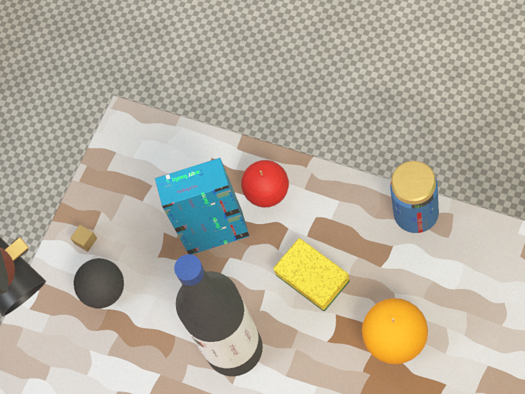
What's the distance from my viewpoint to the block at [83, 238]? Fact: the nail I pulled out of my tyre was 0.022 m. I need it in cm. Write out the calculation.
Real span ≈ 2.9 cm
Edges: (75, 232), (92, 244)
Span in the image = sqrt((92 - 75)^2 + (244 - 232)^2) = 21 px
Focal length ≈ 1250 px
Distance from the camera = focal length * real span / span in the image = 1250 * 2.9 / 21 = 172.6 cm
